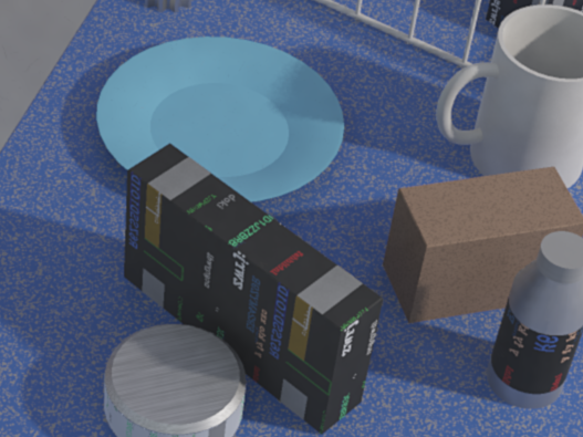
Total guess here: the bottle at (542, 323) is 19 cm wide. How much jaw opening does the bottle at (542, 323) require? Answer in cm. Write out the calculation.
Depth: about 95.7 cm
Edges: (506, 308), (582, 331)
Size in the image = sqrt((582 - 506)^2 + (331 - 308)^2) = 79 px
Focal length: about 1600 px
Real size = depth * size in the image / focal length = 95.7 * 79 / 1600 = 4.7 cm
